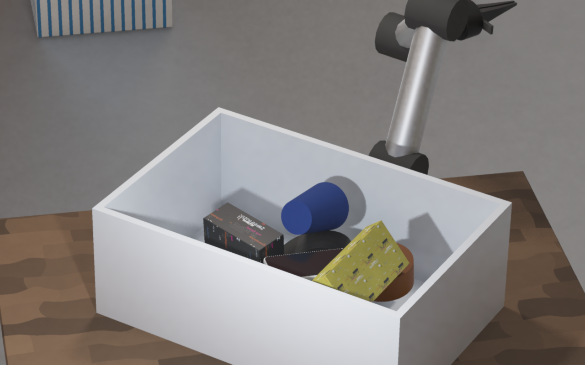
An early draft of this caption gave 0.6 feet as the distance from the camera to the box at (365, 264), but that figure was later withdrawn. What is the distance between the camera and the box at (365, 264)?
12.6 feet
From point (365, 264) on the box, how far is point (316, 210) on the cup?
0.5 feet
